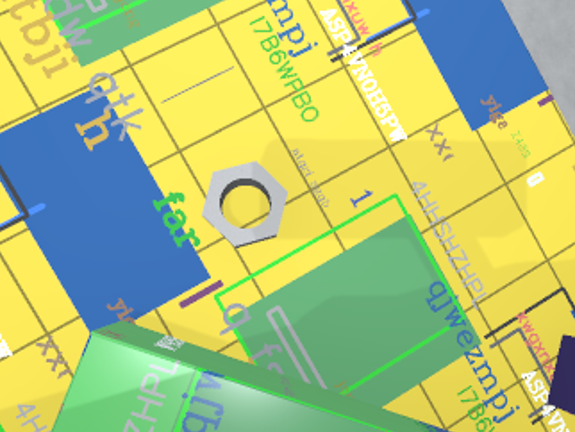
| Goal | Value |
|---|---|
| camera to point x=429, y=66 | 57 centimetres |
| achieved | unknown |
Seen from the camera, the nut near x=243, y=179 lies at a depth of 16.7 centimetres.
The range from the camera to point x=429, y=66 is 18.8 centimetres.
